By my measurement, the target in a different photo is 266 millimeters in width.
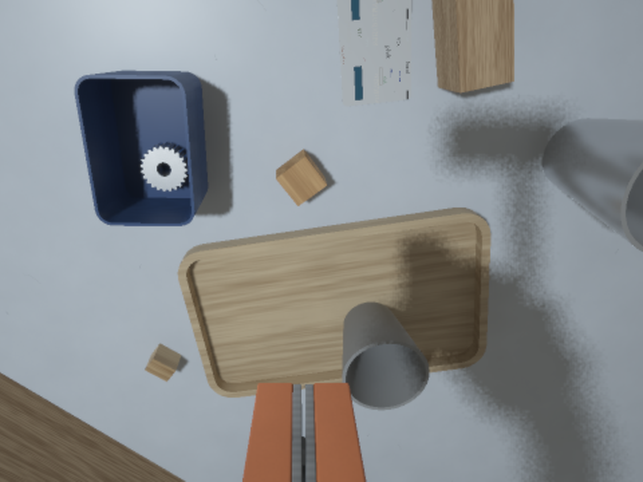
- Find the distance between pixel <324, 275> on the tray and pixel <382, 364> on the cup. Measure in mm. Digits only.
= 100
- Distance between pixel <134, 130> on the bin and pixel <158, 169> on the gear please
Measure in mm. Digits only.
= 37
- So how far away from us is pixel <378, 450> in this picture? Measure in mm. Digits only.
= 506
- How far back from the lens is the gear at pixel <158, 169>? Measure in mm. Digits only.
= 340
